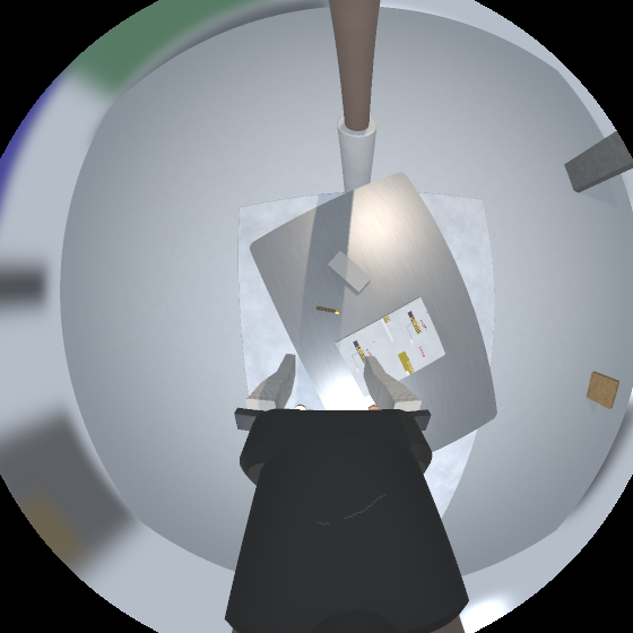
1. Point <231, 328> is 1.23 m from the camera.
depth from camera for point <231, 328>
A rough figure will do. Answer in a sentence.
No need to estimate: it's 1.23 m.
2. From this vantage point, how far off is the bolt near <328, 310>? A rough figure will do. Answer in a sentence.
The depth is 0.41 m.
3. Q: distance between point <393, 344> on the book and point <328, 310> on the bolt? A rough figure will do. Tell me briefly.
0.14 m
